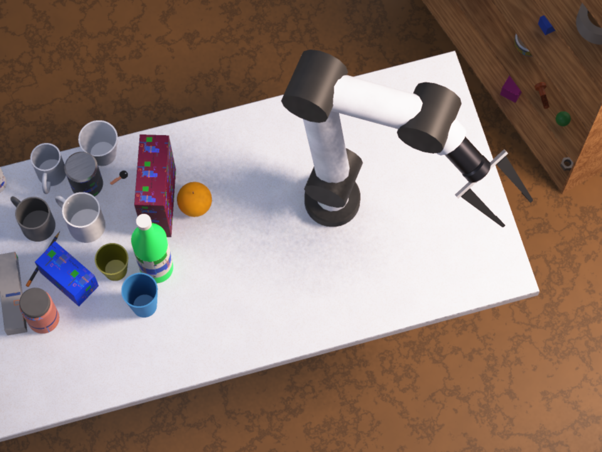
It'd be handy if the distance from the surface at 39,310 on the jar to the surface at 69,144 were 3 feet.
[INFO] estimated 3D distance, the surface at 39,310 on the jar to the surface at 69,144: 4 feet
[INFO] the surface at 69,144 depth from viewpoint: 14 feet
